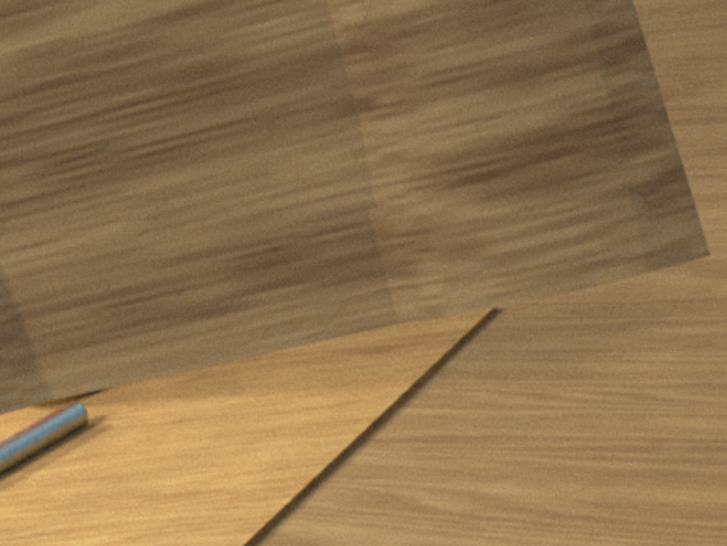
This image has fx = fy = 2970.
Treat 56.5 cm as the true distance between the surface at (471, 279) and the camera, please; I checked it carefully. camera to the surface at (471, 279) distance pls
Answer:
56.5 cm
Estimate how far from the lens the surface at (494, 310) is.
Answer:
103.6 cm
